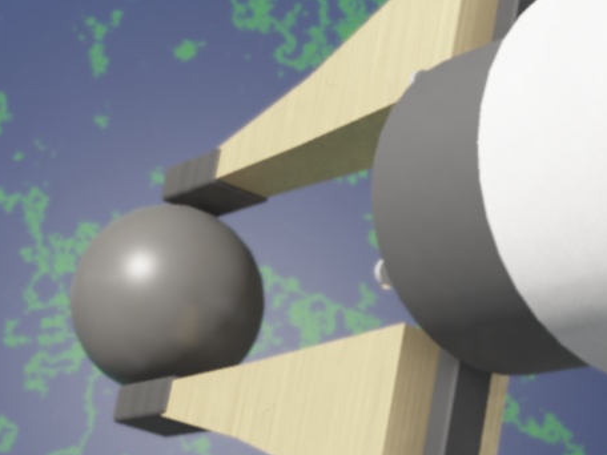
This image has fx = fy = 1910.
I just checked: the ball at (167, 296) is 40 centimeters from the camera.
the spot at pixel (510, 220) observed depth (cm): 27.3
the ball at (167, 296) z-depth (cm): 40
